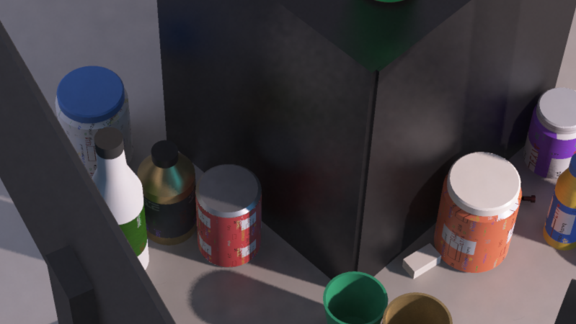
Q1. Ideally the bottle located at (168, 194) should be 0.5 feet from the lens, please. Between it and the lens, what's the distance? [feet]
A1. Maybe 5.5 feet.

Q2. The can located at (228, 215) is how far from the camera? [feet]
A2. The depth is 5.4 feet.

